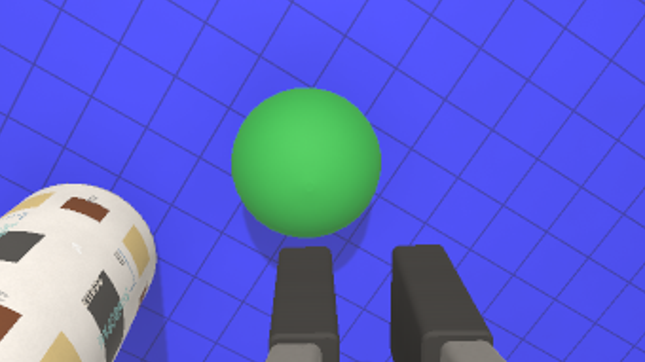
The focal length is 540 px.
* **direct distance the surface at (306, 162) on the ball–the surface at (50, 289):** 8.6 centimeters
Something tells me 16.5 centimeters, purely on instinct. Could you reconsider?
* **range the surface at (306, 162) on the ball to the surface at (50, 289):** 8.6 centimeters
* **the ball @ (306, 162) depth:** 17.9 centimeters
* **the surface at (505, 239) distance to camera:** 25.5 centimeters
